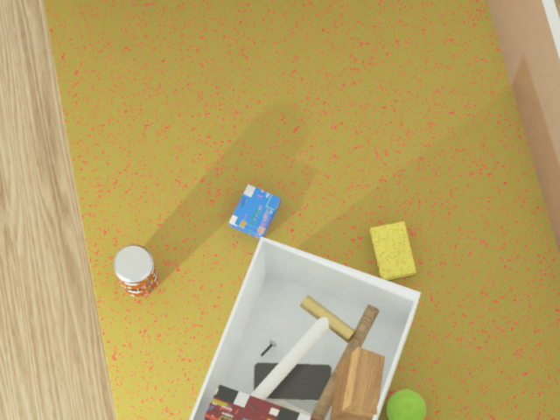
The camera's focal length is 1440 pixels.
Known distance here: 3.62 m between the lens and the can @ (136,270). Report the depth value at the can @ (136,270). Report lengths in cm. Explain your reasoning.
Depth = 362.0 cm, as given
Answer: 362.0 cm
